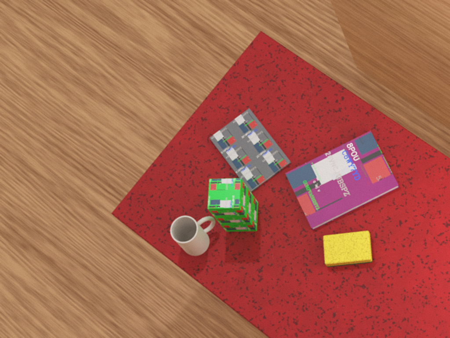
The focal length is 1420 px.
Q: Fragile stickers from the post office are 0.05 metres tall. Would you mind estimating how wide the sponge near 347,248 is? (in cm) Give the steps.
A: Distance: about 326.8 cm
Edge pixels: (345, 233), (349, 264)
Size in the image = sqrt((349 - 345)^2 + (264 - 233)^2) = 31 px
Physical size = distance * size in the image / focal length = 326.8 * 31 / 1420 = 7.1 cm
